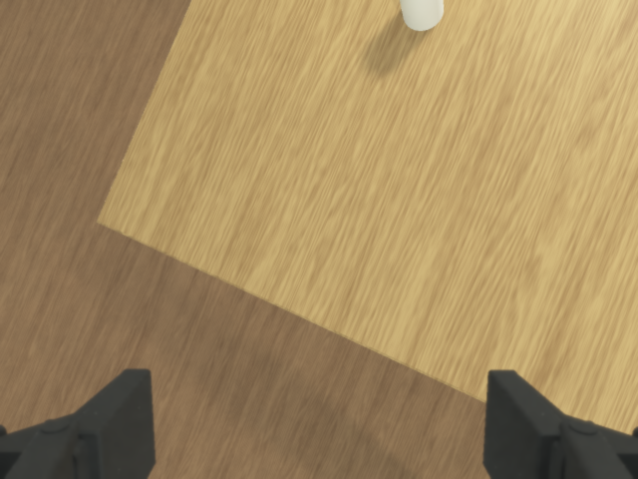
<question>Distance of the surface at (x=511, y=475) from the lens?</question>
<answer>approximately 4.1 inches</answer>
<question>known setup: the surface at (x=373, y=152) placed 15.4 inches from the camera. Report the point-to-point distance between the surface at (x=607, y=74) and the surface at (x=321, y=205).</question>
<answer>approximately 8.9 inches</answer>
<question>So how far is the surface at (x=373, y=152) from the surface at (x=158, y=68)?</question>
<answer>approximately 50.4 inches</answer>
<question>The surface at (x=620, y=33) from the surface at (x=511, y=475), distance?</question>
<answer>approximately 14.2 inches</answer>
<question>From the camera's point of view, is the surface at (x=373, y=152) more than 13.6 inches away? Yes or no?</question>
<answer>yes</answer>
